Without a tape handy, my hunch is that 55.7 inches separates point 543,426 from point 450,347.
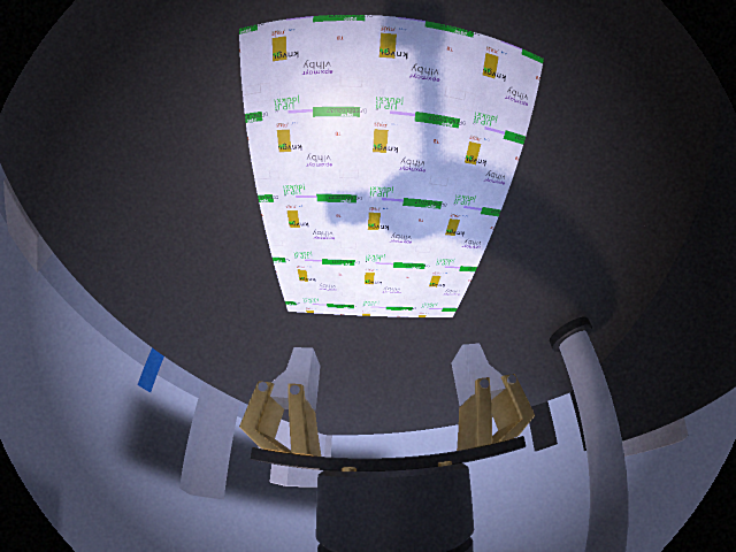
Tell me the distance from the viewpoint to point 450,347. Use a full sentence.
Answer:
Point 450,347 sits 14.5 inches from the camera.
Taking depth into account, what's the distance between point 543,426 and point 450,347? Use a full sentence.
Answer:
The Euclidean distance from point 543,426 to point 450,347 measures 55.1 inches.
